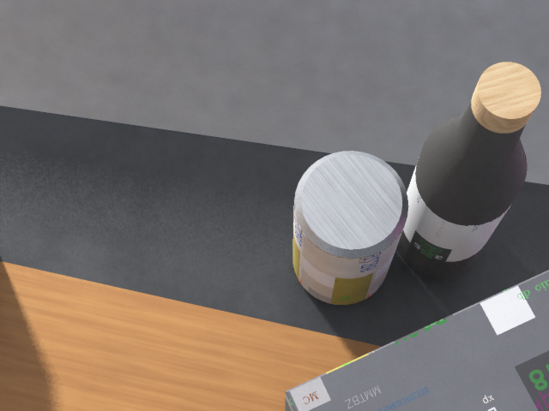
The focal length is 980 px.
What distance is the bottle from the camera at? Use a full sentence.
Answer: Seen from the camera, the bottle lies at a depth of 52 cm.
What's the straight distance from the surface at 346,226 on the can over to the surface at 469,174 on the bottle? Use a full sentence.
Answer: The surface at 346,226 on the can and the surface at 469,174 on the bottle are 7.8 cm apart.
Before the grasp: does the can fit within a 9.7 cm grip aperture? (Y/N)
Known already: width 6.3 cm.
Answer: Y
